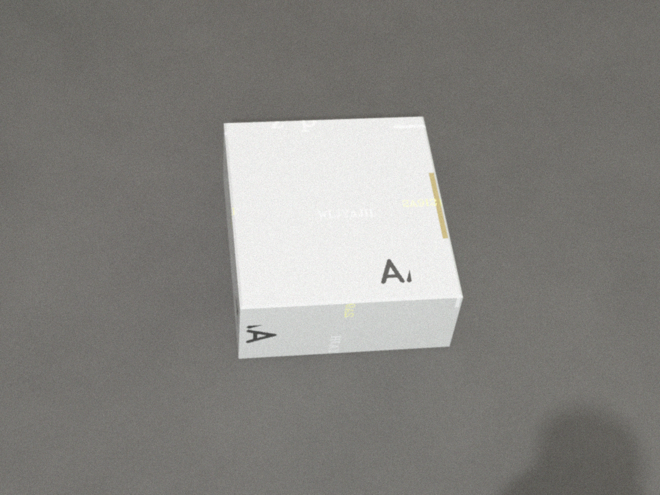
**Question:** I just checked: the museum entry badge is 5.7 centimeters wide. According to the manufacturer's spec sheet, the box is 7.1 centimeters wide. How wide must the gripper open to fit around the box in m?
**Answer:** 0.071 metres

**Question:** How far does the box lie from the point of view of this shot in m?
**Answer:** 0.396 metres

